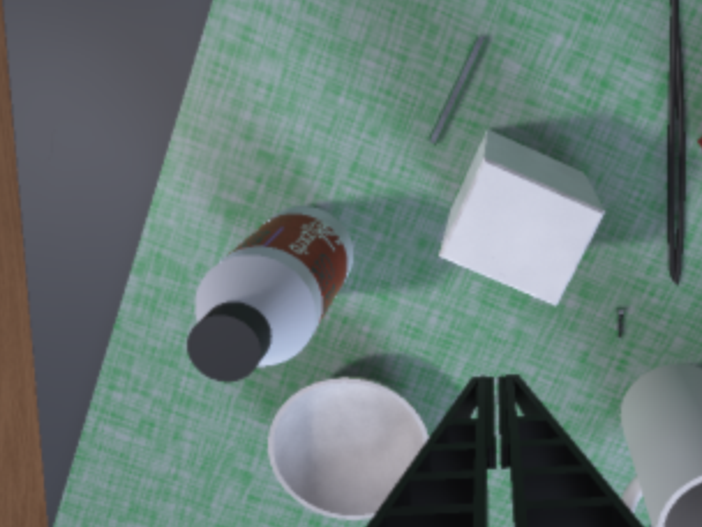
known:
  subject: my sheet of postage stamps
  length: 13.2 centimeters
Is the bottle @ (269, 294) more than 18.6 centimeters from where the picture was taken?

Yep.

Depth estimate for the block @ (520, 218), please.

27.3 centimeters.

